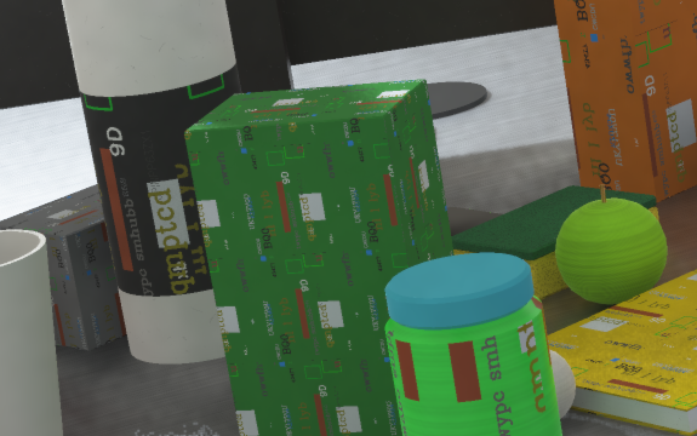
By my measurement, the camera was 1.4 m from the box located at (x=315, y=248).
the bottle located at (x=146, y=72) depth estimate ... 1.55 m
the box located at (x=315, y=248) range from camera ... 1.4 m
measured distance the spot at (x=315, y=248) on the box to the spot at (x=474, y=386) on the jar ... 0.16 m
